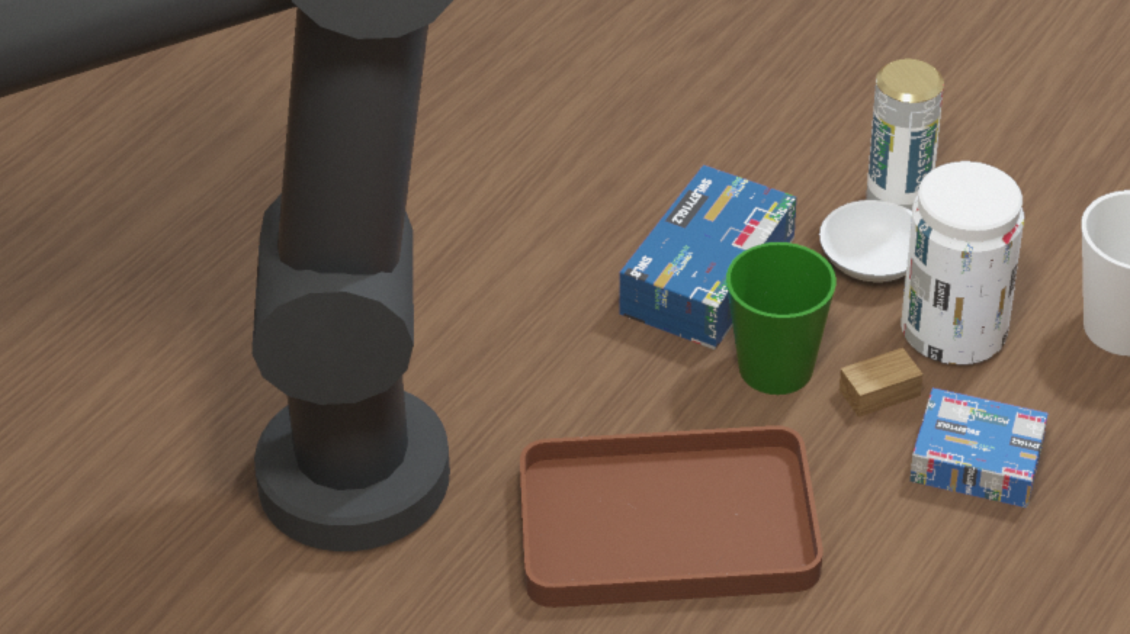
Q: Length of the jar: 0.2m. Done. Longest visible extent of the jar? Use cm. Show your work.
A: Real span ≈ 20.0 cm (your figure)
So the length is 20.0 cm.
